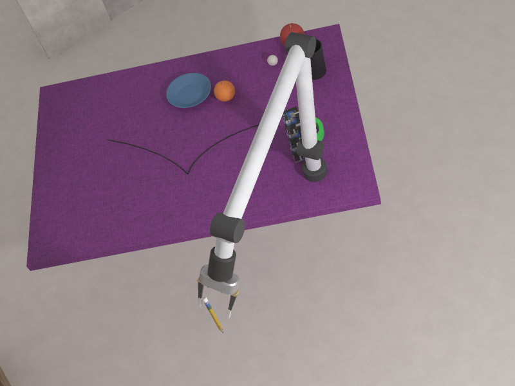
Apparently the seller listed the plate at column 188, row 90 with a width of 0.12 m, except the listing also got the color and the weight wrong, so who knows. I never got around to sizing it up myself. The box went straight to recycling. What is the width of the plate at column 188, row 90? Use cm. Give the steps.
Distance from the camera ≈ 249.3 cm
Edges: (168, 100), (209, 80)
Span in pixels = sqrt((209 - 168)^2 + (100 - 80)^2) = 46 px
Focal length ≈ 810 px
Real span = distance from the camera * span in pixels / focal length = 249.3 * 46 / 810 = 14.2 cm
